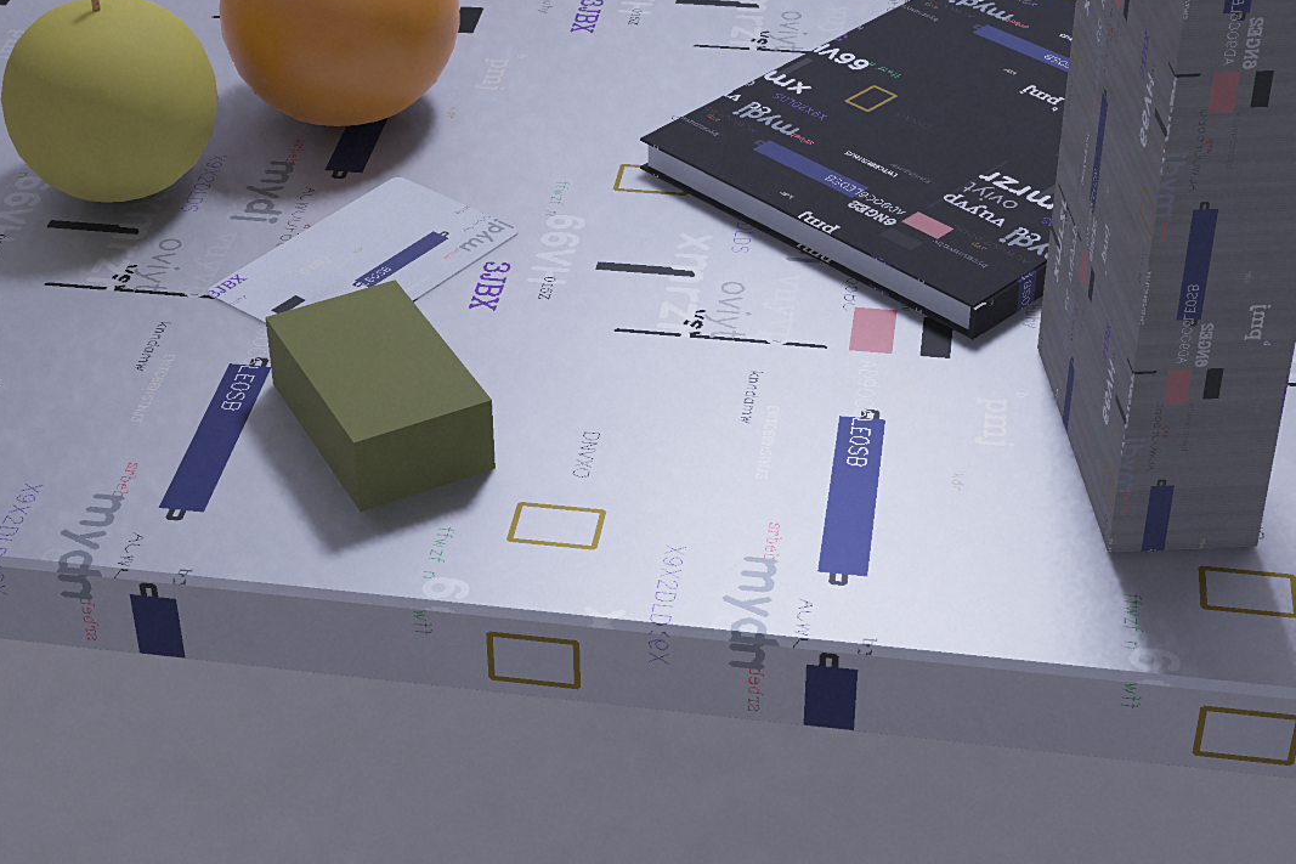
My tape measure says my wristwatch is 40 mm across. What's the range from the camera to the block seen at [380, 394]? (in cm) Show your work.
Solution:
True size ~ 5.0 cm
Edges: (297, 419), (464, 366)
Apparent size = sqrt((464 - 297)**2 + (419 - 366)**2) = 175 px
Focal length ~ 2410 px
Depth = focal length * true size / apparent size = 2410 * 5.0 / 175 = 68.9 cm
